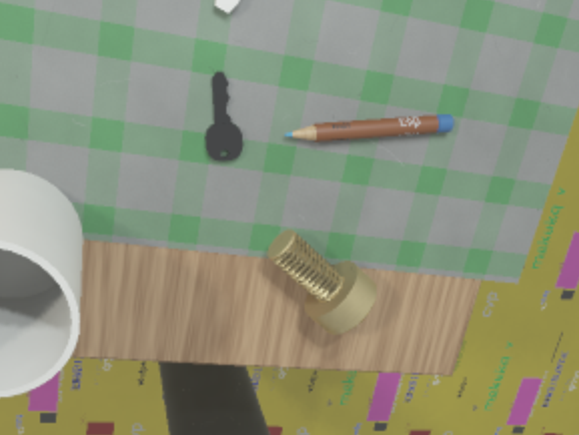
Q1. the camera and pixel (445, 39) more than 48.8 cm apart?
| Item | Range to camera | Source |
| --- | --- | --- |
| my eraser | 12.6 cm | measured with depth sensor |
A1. No.

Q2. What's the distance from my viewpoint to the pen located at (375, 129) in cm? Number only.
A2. 39.5

